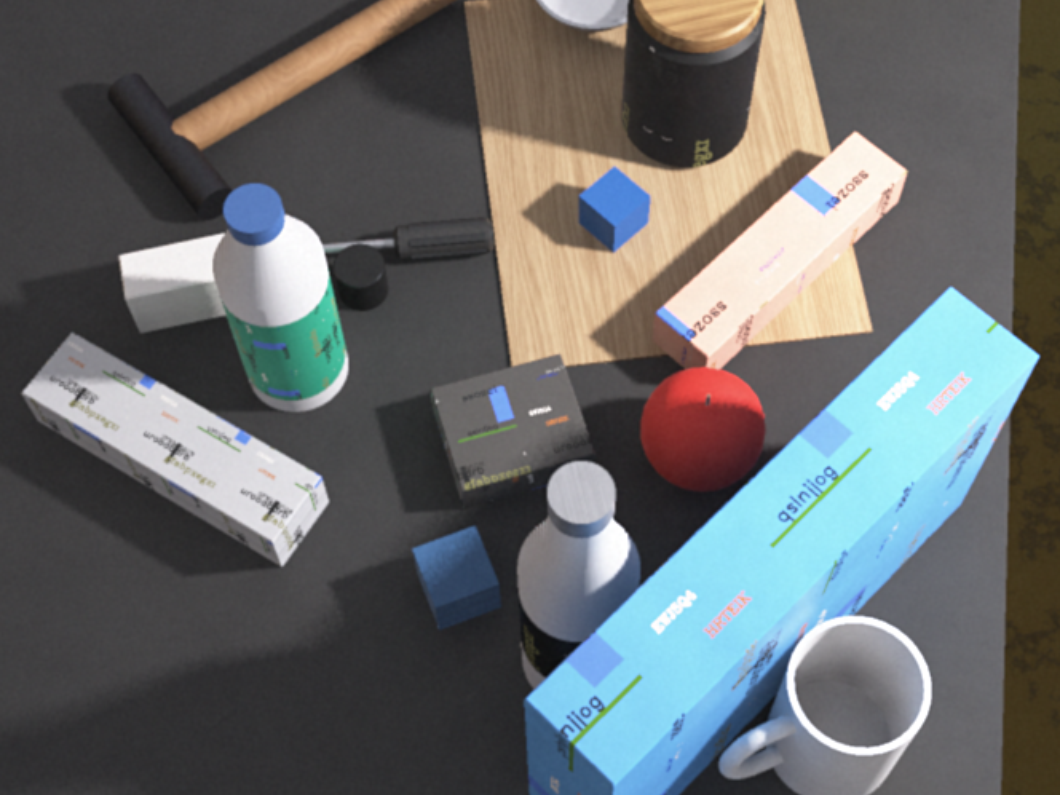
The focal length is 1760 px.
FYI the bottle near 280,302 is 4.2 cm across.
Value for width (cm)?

4.2 cm

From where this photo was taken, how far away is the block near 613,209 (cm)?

78.2 cm

